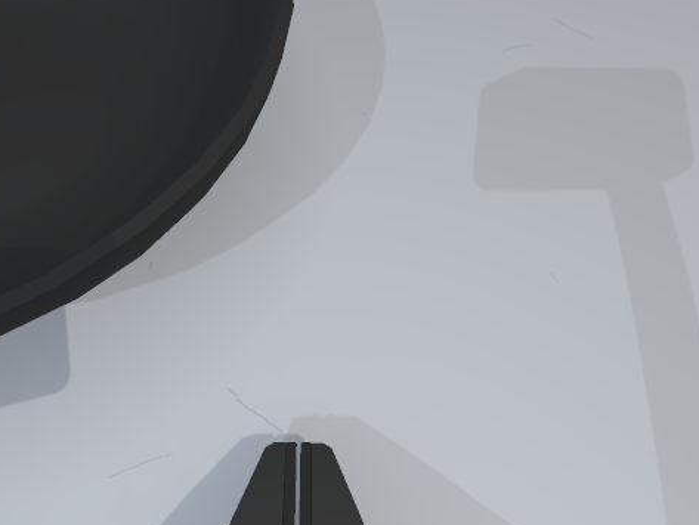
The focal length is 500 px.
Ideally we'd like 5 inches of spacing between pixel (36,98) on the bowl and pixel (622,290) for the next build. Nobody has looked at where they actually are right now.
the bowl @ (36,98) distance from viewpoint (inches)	6
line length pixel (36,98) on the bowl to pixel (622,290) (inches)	7
